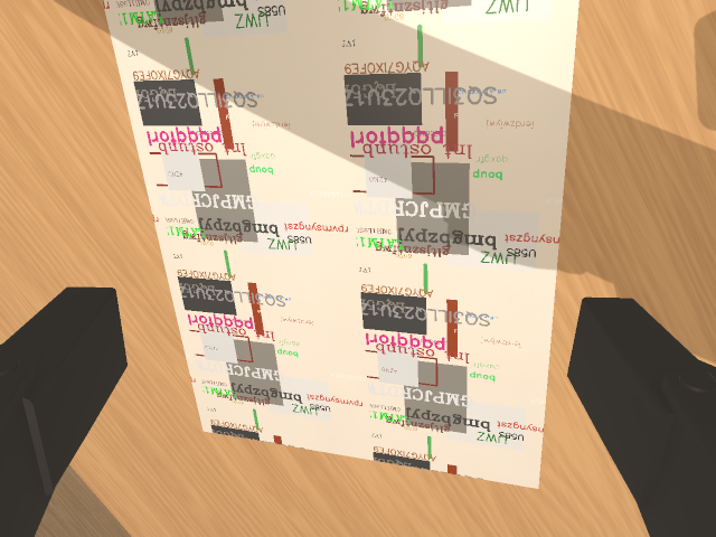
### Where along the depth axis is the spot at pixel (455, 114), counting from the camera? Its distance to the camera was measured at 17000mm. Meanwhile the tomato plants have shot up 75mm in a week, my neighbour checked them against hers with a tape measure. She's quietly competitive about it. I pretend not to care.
17000mm can't be right. It looks like about 269mm.

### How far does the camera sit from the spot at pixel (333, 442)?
Approx. 379mm

